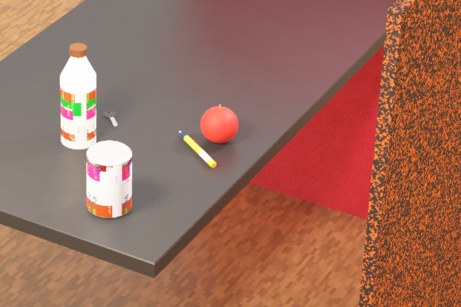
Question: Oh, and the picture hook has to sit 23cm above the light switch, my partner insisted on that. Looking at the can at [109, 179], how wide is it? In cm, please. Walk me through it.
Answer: Depth ≈ 275.9 cm
Endpoints: (86, 180), (131, 180)
Span in the image = 131 − 86 = 45 px
Focal length ≈ 1690 px
Actual span = depth × span in the image / focal length = 275.9 × 45 / 1690 = 7.3 cm
